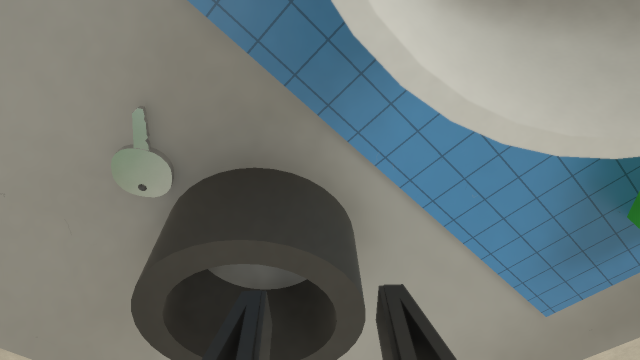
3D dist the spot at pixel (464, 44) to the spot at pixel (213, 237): 4.2 inches.
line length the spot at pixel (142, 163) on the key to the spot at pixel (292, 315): 4.4 inches.
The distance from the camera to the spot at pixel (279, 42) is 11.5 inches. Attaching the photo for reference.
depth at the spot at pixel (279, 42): 11.5 inches.
